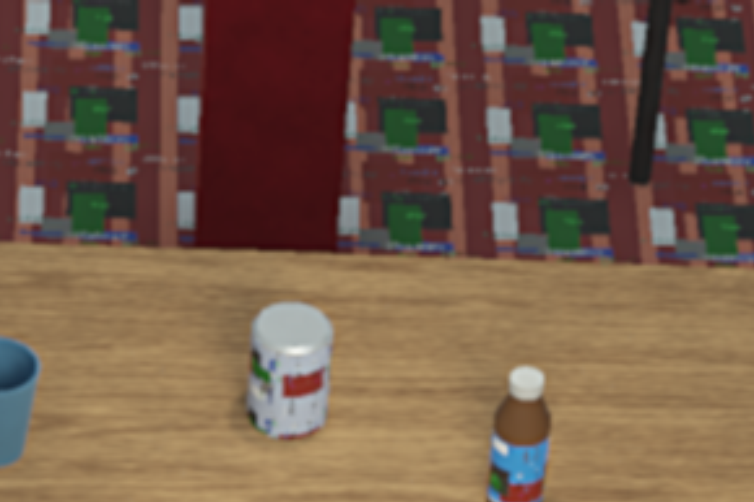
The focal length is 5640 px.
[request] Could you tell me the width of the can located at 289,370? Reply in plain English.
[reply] Maybe 0.07 m.
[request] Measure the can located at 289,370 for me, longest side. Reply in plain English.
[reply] About 0.12 m, I think.
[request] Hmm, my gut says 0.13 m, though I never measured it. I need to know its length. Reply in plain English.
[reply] About 0.12 m, I think.
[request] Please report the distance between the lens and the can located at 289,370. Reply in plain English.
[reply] Somewhere near 5.14 m.
